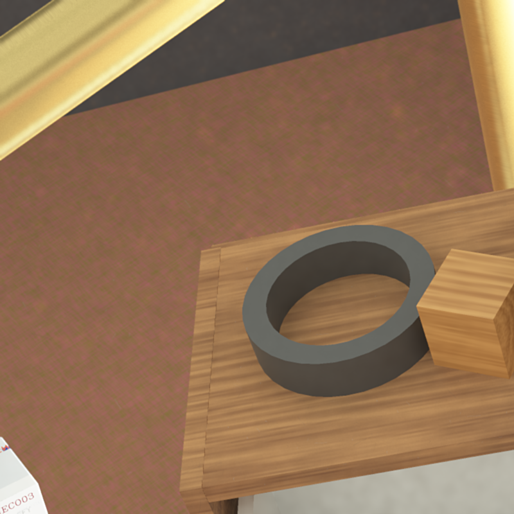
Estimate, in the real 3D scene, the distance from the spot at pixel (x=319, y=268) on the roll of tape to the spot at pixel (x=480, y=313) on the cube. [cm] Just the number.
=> 12.9
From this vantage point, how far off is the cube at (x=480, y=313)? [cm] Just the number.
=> 87.2
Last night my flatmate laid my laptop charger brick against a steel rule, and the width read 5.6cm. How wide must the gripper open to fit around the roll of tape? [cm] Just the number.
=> 9.6
